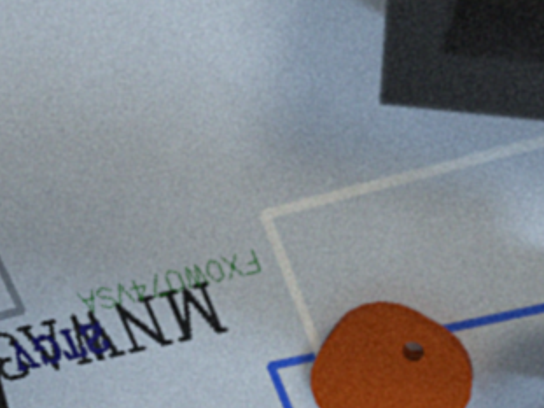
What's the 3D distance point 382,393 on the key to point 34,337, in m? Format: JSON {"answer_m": 0.071}
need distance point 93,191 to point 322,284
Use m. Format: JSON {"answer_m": 0.046}
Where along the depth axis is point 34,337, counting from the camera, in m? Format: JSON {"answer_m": 0.175}
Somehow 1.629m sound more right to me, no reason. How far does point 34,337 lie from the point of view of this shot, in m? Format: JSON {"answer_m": 0.175}
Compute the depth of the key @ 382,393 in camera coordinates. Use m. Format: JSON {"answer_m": 0.154}
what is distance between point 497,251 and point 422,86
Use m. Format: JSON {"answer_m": 0.058}
